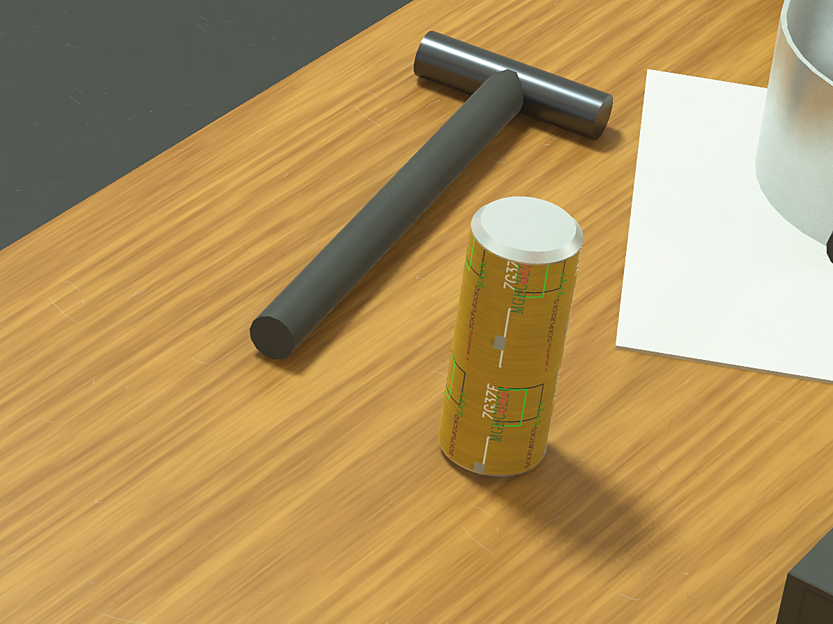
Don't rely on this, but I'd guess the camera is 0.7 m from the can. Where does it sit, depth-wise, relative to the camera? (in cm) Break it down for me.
Real size ~ 14.0 cm
Endpoints: (488, 476), (532, 198)
Apparent size = sqrt((532 - 488)**2 + (476 - 198)**2) = 281 px
Focal length ~ 3690 px
Distance = focal length * real size / apparent size = 3690 * 14.0 / 281 = 183.8 cm
